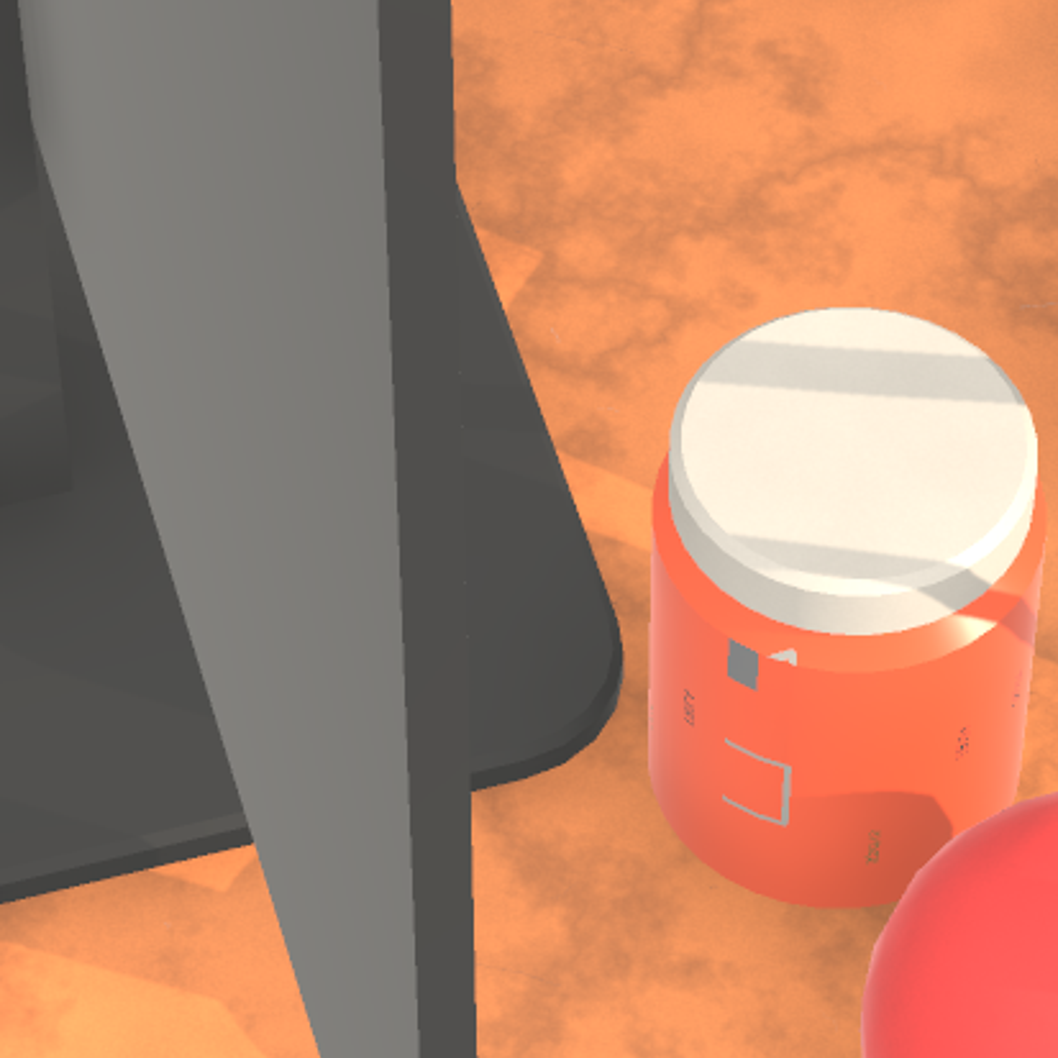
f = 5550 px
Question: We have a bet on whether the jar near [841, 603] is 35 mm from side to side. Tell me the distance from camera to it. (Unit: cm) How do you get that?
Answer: Actual size ≈ 6.7 cm
Edges: (652, 604), (1037, 611)
Size in pixels = √((1037 − 652)² + (611 − 604)²) = 385 px
Distance = focal length × actual size ÷ size in pixels = 5550 × 6.7 ÷ 385 = 96.6 cm
